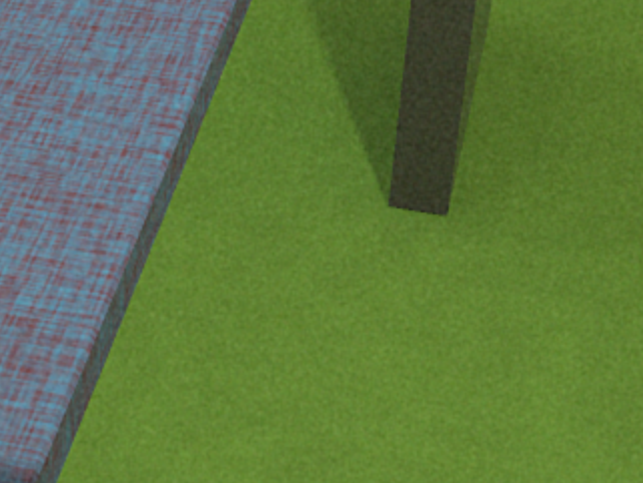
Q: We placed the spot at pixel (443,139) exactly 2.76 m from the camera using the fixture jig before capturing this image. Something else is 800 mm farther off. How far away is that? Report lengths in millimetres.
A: 3560
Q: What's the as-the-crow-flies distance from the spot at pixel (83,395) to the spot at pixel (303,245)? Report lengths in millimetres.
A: 1883
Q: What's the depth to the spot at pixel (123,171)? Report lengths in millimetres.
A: 993
